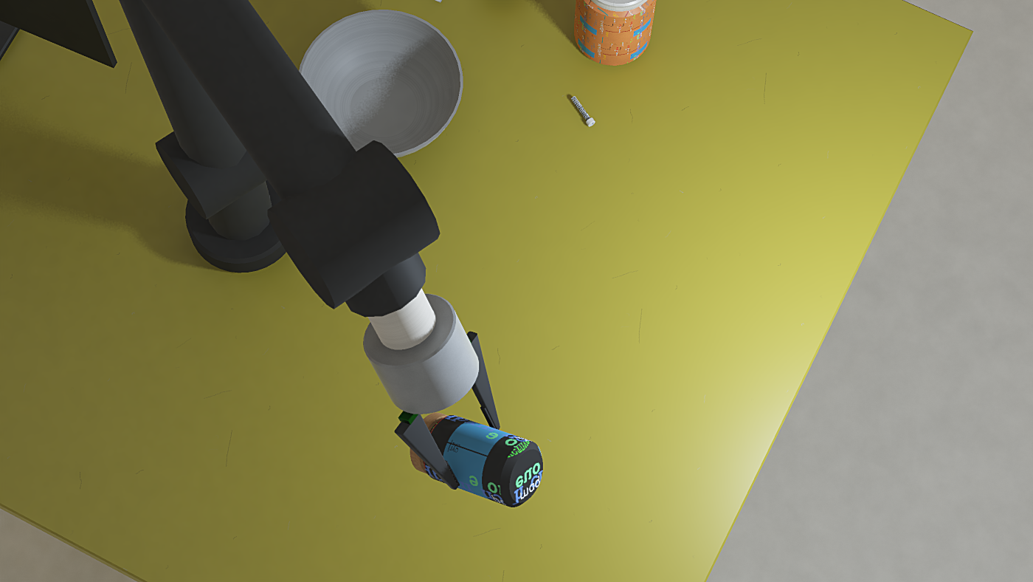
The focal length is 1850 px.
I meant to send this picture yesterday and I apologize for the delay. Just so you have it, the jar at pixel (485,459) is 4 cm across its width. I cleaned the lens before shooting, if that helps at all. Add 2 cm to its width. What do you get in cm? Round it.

6

